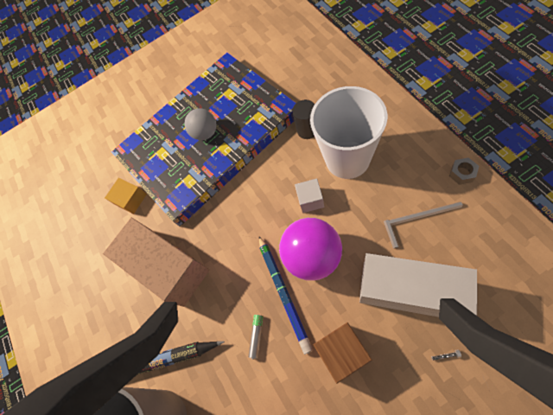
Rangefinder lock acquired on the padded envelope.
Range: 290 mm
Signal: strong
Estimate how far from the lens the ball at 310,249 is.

approximately 354 mm

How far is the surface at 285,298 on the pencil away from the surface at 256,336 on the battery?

approximately 50 mm

